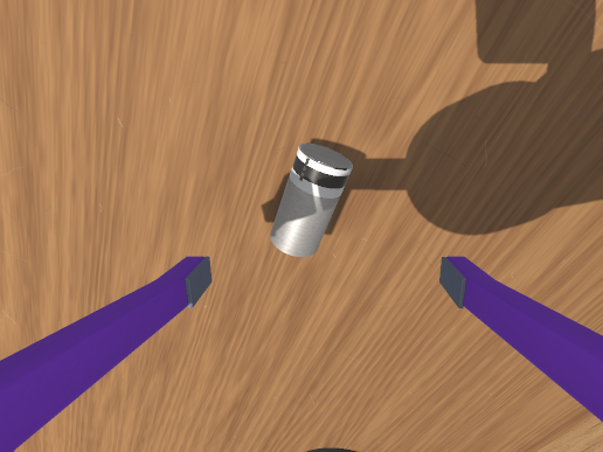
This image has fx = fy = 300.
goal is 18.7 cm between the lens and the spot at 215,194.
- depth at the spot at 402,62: 12.2 cm
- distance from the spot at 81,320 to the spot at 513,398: 29.6 cm
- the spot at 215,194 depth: 16.6 cm
